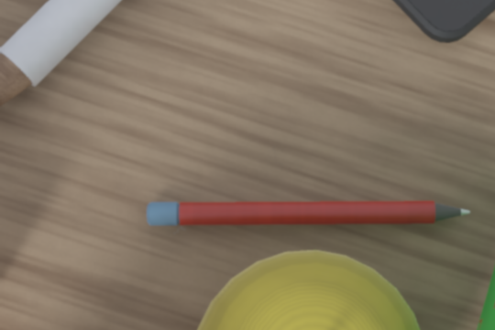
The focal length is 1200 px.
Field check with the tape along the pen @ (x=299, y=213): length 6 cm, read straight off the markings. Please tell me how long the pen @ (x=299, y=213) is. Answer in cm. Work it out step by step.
Actual span ≈ 6.0 cm (as stated)
Answer: 6.0 cm
